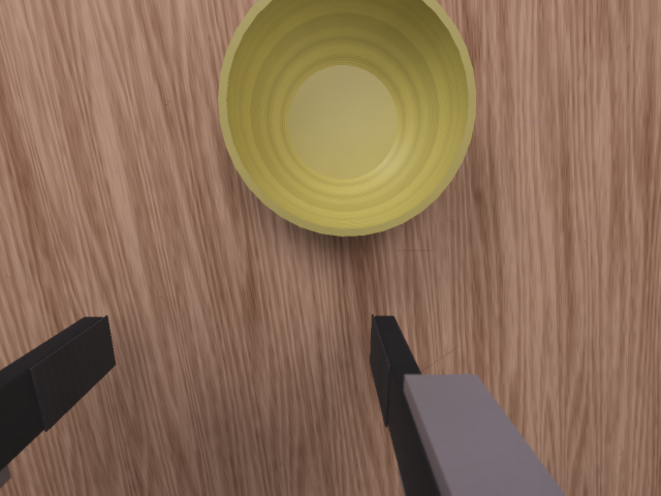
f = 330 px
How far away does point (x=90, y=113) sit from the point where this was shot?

0.149 m

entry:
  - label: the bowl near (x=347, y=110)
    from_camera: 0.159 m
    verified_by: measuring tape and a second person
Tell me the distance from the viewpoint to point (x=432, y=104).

0.149 m

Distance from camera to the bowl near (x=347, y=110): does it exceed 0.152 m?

yes

